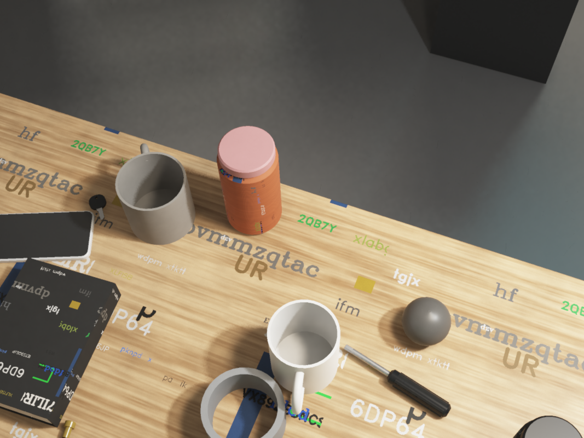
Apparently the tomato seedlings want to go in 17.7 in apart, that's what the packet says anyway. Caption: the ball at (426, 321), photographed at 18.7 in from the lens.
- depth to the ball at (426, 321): 18.7 in
